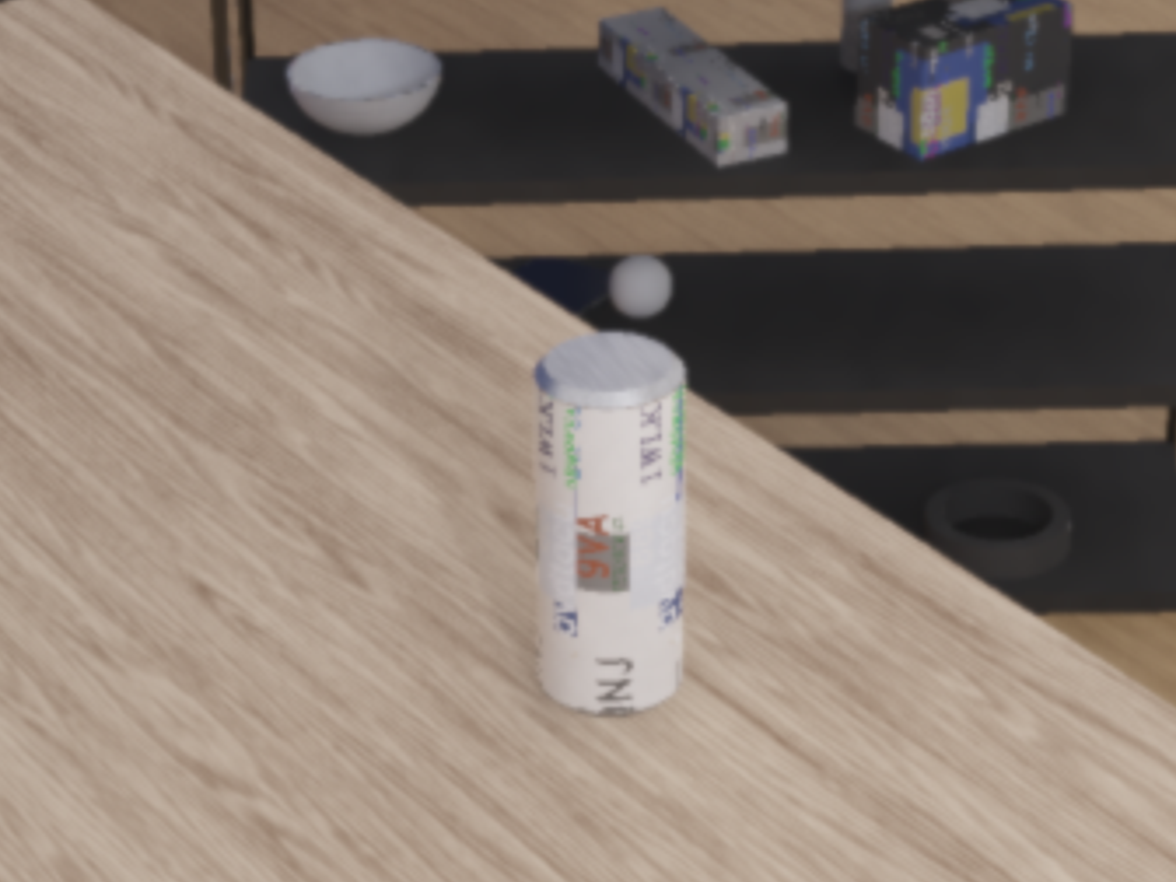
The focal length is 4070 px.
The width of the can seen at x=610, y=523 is 0.05 m.
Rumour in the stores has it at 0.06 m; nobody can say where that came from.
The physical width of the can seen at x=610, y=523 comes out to 0.05 m.
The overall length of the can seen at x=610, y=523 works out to 0.14 m.
